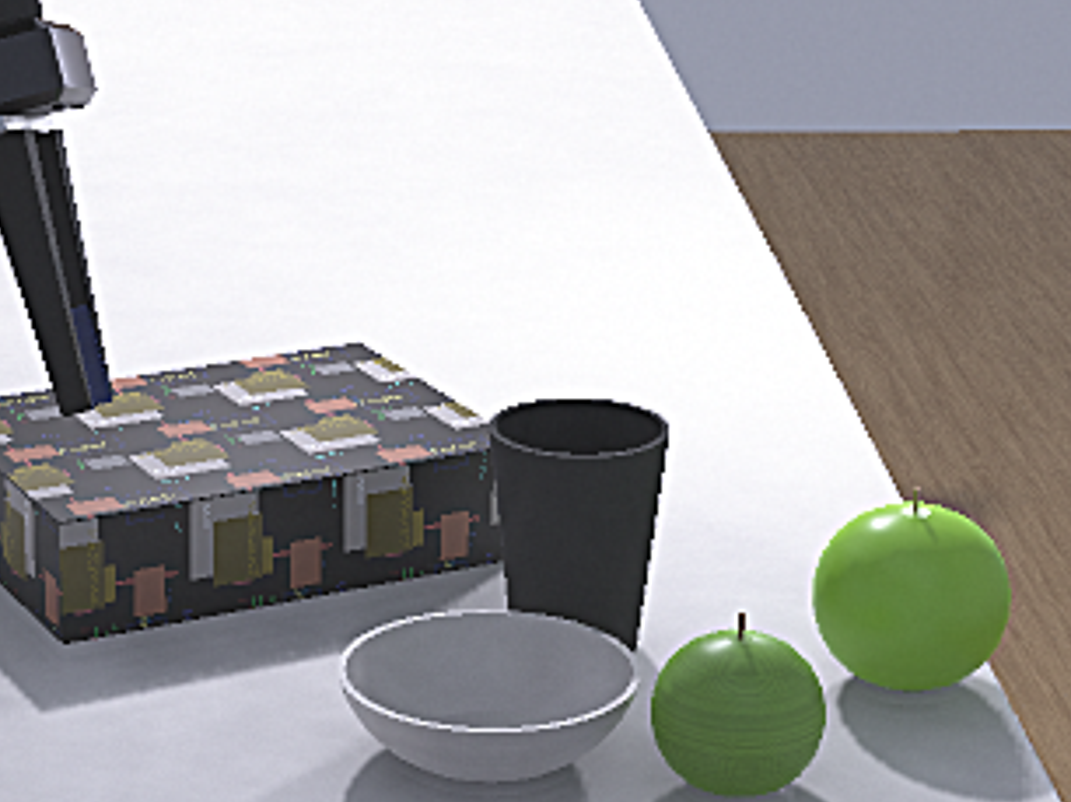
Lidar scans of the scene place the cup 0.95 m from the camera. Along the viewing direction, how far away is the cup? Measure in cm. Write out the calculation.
Depth = 95.0 cm (from the question)
There's nothing to calculate: the depth is 95.0 cm.
